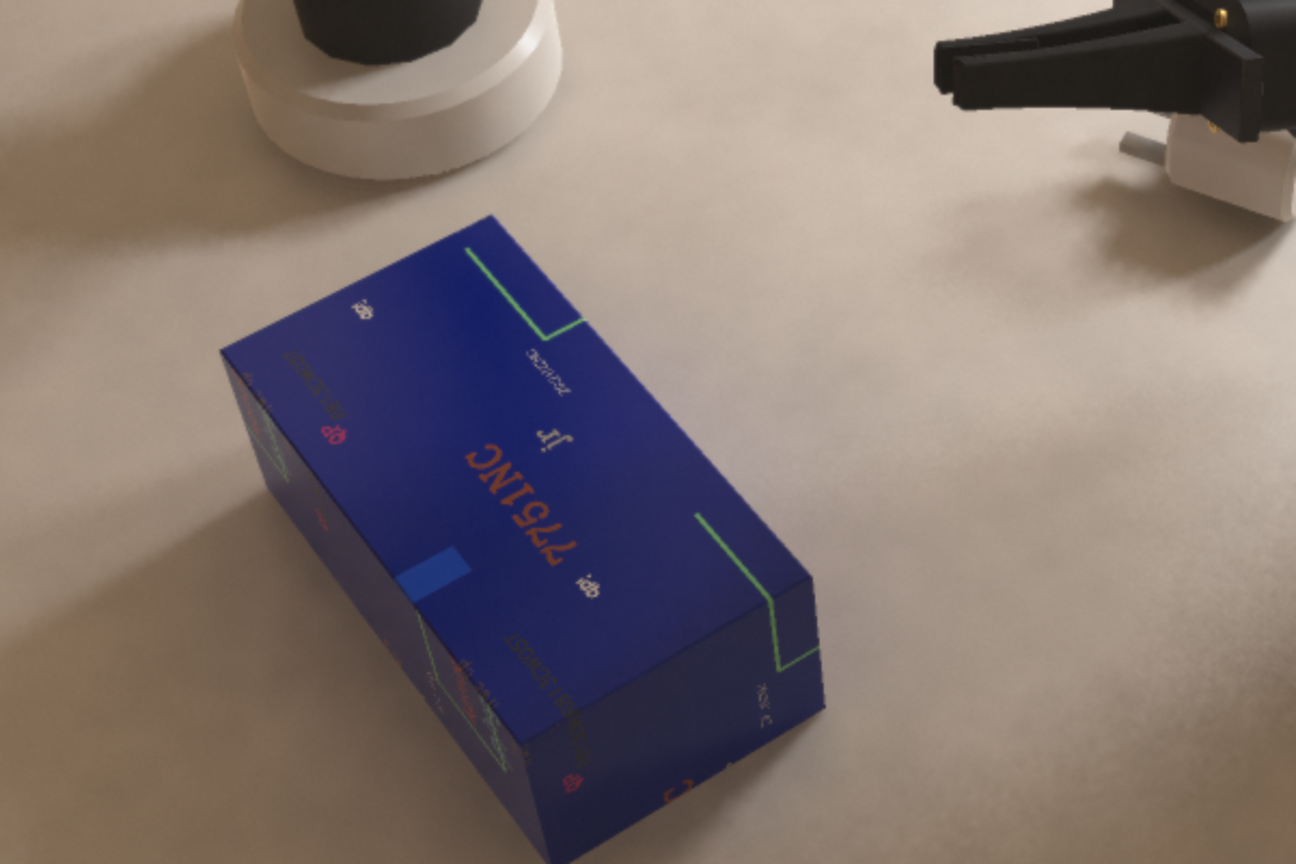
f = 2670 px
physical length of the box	18.4 cm
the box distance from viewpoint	73.4 cm
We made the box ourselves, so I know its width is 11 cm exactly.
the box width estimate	11 cm
